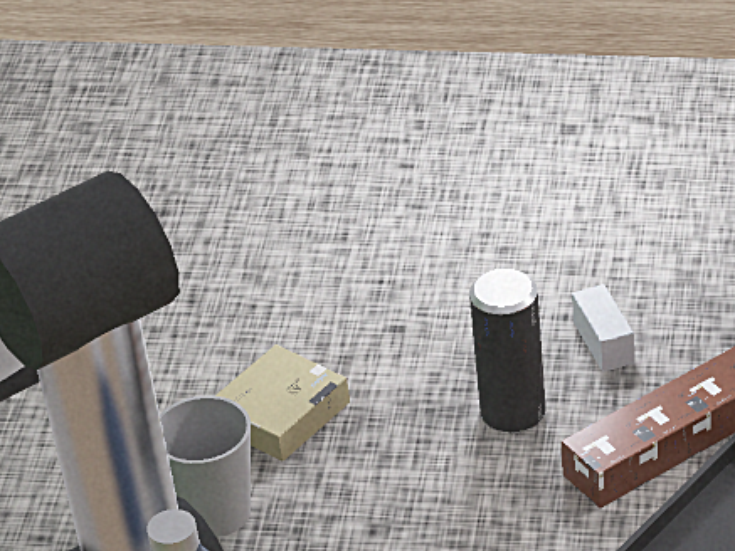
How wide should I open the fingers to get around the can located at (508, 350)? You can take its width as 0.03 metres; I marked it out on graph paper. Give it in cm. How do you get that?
True span: about 3.0 cm (your figure)
So the width is 3.0 cm.
